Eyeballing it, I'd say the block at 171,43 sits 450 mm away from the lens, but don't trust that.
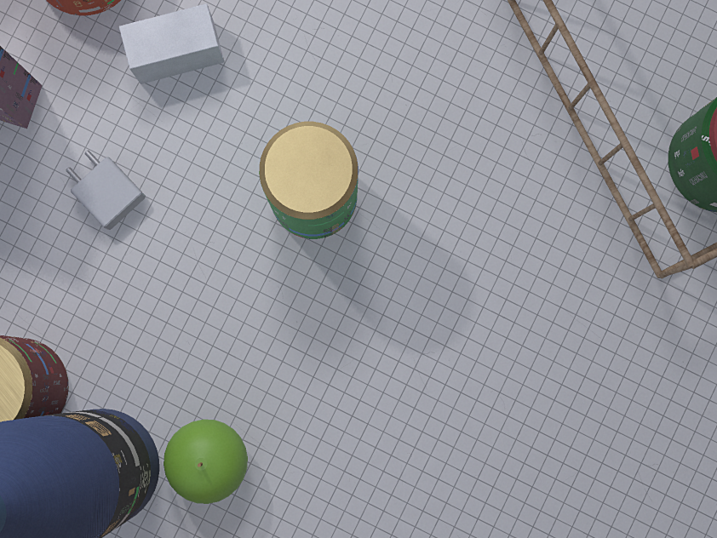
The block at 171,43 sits 861 mm from the camera.
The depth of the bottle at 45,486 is 618 mm.
